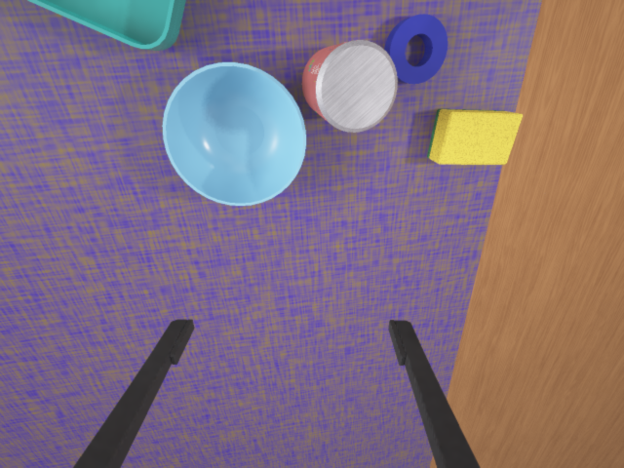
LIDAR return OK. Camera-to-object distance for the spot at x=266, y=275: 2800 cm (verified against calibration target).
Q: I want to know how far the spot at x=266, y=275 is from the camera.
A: About 48.3 cm, going by the photo. Is 2800 cm a typo?
